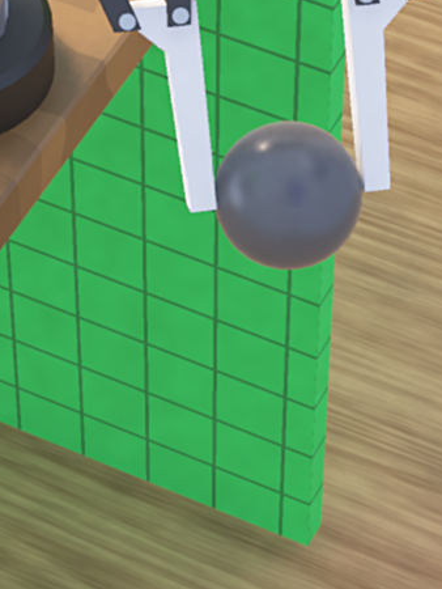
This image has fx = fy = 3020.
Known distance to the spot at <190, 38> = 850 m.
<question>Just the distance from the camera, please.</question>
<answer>About 847 millimeters, going by the photo. Is 850 m a typo?</answer>
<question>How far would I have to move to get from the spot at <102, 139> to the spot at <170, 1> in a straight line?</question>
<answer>Around 943 millimeters.</answer>
